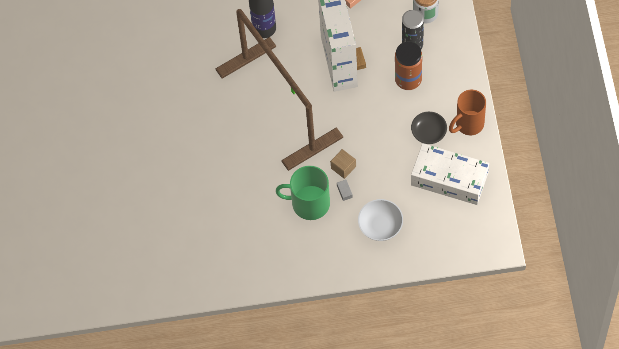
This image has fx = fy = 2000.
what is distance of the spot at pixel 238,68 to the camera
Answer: Estimated at 4.96 m.
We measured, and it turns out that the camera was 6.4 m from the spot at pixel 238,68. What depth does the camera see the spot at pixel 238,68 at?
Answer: 6.4 m.
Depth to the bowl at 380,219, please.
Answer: The depth is 6.15 m.
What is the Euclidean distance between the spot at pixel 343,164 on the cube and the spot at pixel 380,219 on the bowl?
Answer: It comes to 0.21 m.
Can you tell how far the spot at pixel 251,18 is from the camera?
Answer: Depth: 6.38 m.
